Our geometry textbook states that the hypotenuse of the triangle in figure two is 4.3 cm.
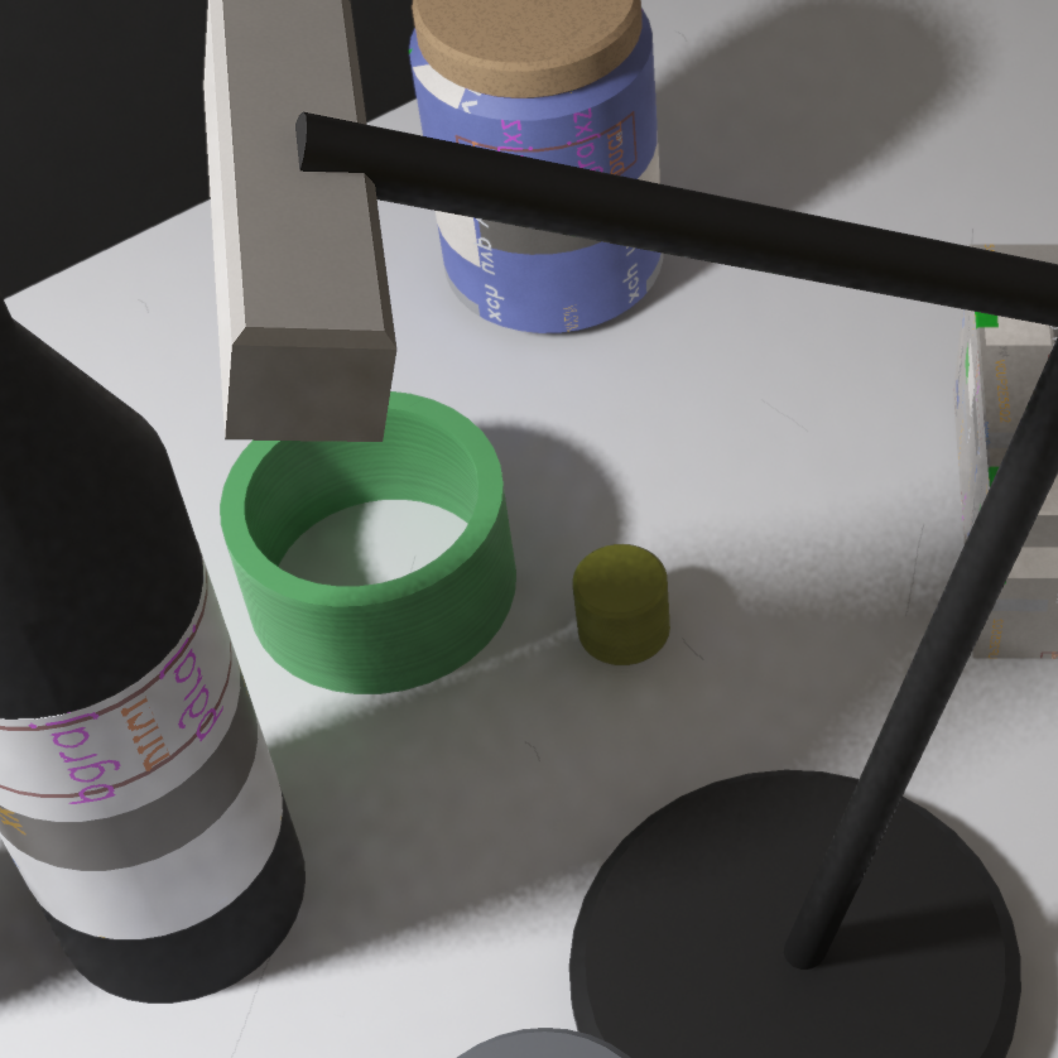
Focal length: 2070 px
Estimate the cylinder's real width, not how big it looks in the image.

Approximately 3 cm

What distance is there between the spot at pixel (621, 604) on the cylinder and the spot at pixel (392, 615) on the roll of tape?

Approximately 7.3 cm

